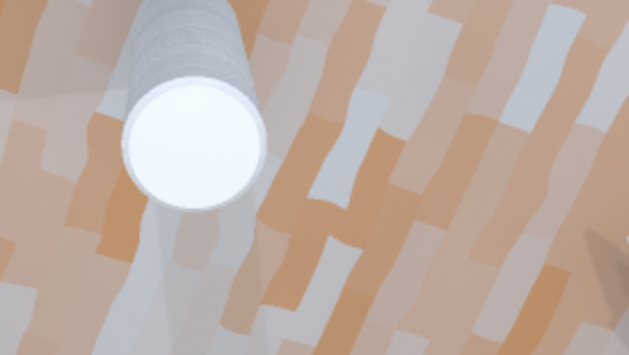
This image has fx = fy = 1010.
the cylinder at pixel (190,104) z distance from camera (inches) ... 7.3
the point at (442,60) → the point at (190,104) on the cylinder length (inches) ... 4.5
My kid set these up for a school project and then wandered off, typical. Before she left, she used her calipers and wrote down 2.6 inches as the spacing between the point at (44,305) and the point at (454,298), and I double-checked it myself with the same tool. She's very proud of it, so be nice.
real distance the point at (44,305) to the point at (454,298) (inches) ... 2.6
